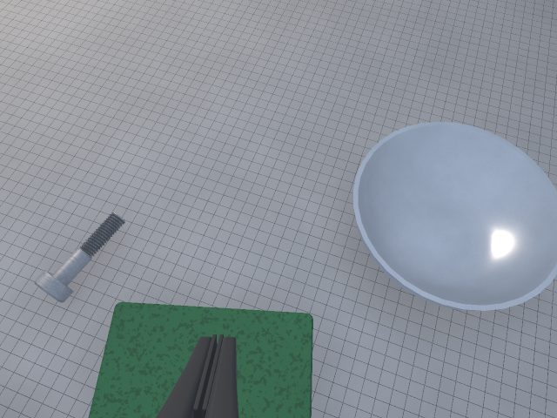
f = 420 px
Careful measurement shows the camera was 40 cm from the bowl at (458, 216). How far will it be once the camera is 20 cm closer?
20 cm

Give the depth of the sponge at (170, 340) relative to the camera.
30 cm

